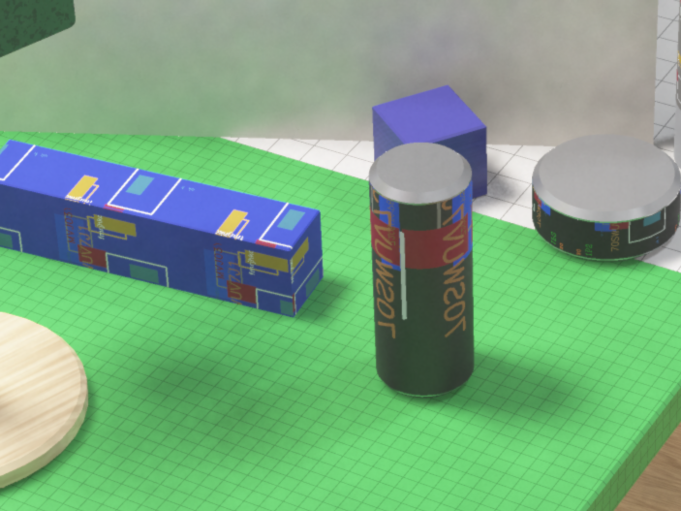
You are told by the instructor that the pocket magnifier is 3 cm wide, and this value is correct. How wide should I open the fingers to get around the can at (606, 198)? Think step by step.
Depth ≈ 167.1 cm
Endpoints: (532, 197), (680, 197)
Size in pixels = 680 − 532 = 148 px
Focal length ≈ 2960 px
Actual size = depth × size in pixels ÷ focal length = 167.1 × 148 ÷ 2960 = 8.4 cm
